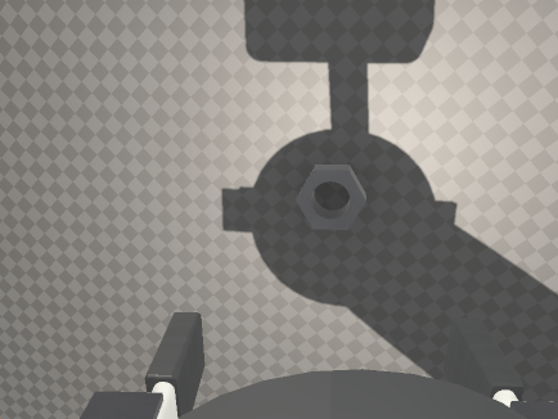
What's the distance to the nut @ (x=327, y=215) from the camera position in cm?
22.8 cm
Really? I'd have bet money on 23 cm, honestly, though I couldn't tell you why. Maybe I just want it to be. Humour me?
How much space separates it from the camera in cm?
22.8 cm
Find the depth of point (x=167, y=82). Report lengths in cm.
23.5 cm
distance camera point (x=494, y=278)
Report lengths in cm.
23.2 cm
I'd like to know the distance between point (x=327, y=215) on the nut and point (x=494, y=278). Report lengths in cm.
9.9 cm
